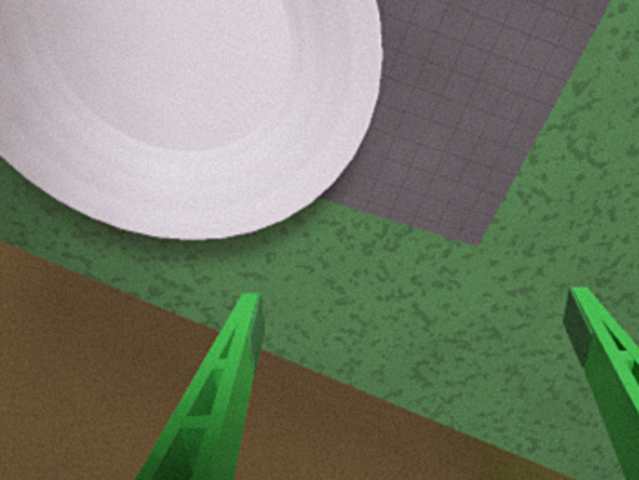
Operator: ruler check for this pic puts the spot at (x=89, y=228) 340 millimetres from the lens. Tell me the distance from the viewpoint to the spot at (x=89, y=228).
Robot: 340 millimetres
